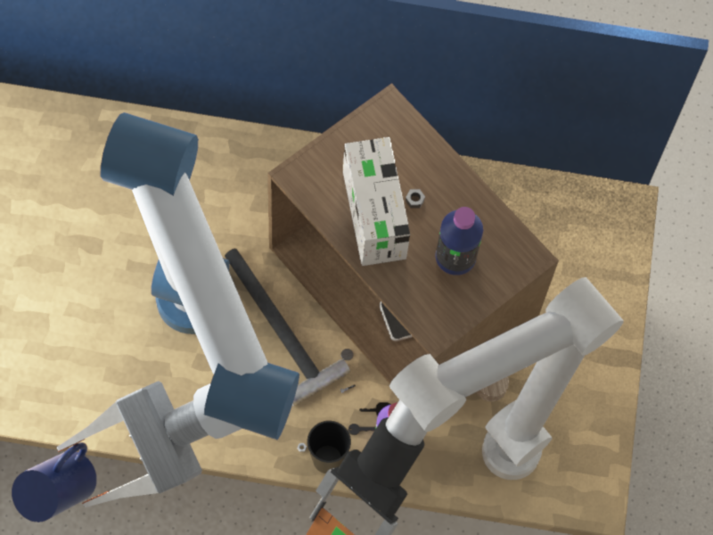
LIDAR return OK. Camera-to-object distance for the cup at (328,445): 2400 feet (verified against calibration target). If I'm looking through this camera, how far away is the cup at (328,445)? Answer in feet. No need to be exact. About 9 feet, going by the photo. Is 2400 feet a typo?
